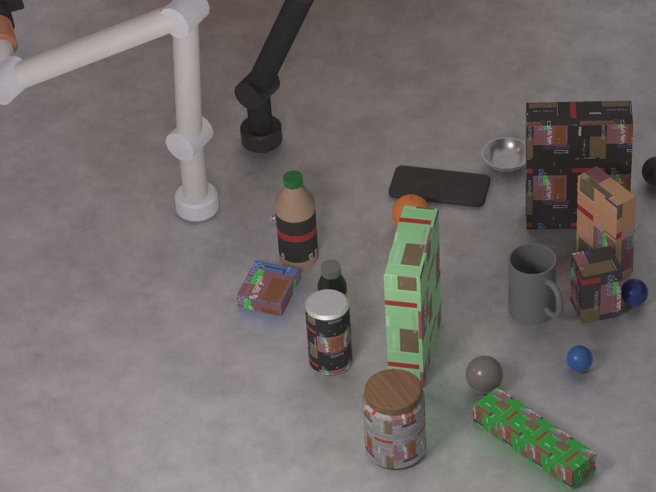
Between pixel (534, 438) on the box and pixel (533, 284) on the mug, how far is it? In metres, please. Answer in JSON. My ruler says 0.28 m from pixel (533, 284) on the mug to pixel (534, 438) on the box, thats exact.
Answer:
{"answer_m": 0.28}
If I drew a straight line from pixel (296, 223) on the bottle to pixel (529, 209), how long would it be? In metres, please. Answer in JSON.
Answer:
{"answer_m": 0.38}
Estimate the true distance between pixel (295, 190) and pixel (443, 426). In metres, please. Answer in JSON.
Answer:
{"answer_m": 0.46}
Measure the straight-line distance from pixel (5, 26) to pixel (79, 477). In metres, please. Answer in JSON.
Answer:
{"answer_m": 0.74}
